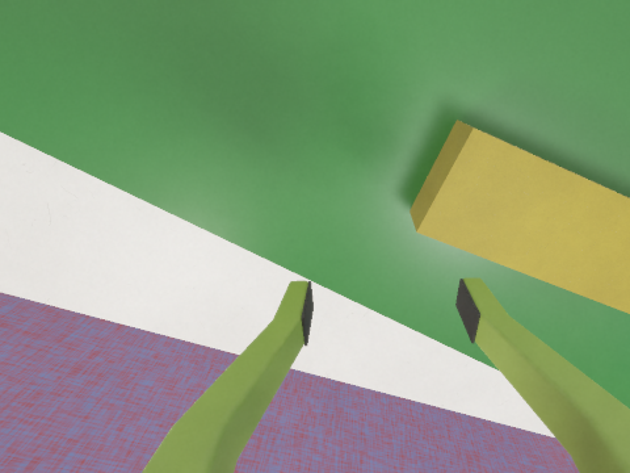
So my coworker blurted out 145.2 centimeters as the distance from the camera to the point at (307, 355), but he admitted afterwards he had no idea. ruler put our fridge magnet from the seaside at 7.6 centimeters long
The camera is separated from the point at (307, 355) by 26.2 centimeters.
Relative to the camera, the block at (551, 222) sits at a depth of 15 centimeters.
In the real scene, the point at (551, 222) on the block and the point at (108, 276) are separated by 28.8 centimeters, point to point.
